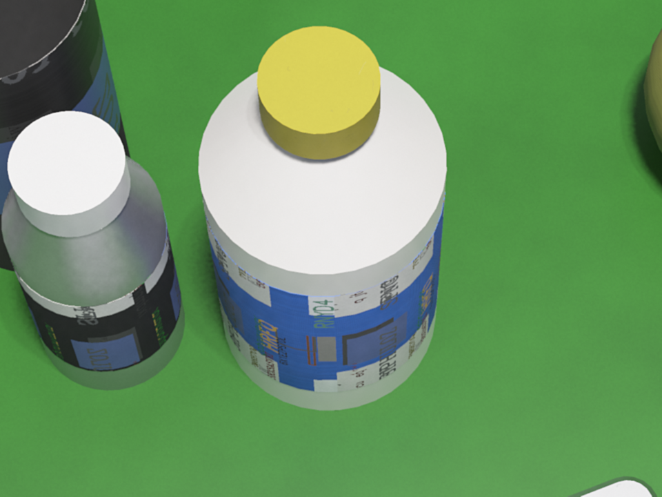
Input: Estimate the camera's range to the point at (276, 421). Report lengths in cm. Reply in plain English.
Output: It's 59.9 cm away.
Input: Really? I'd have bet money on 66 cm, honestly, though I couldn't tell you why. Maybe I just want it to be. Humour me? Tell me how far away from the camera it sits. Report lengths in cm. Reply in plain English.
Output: Estimated at 59.9 cm.
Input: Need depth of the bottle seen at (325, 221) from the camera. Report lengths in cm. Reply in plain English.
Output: Its depth is about 50.6 cm.
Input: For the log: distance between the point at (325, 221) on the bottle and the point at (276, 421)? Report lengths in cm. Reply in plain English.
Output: Straight line: 11.1 cm.
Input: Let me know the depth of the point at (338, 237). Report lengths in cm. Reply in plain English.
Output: Somewhere near 50.8 cm.
